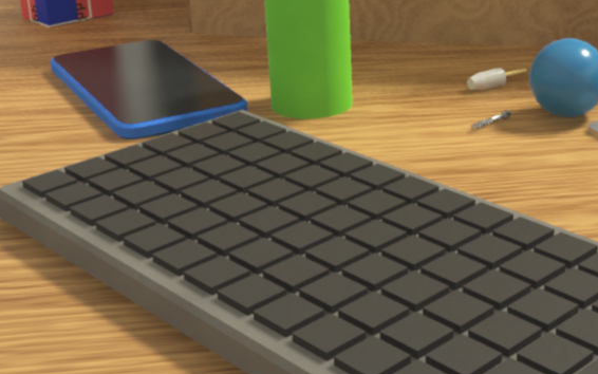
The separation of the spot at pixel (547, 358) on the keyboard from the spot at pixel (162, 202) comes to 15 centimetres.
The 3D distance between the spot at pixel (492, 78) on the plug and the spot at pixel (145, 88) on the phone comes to 16 centimetres.
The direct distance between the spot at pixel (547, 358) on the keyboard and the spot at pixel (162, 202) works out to 15 centimetres.
